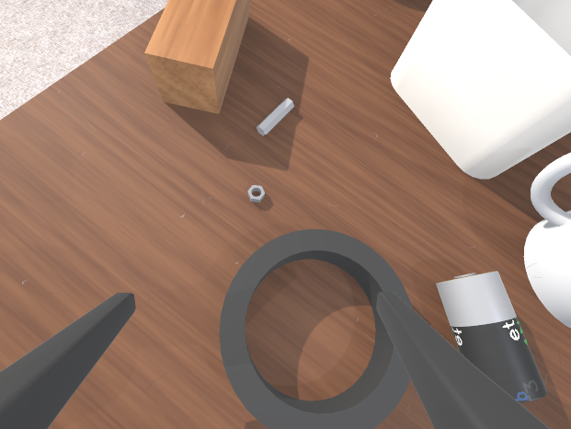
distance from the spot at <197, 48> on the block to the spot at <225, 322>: 15.6 cm.
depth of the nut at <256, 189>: 19.3 cm.
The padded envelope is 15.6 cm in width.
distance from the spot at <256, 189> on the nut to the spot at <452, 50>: 15 cm.
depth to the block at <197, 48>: 17.8 cm.
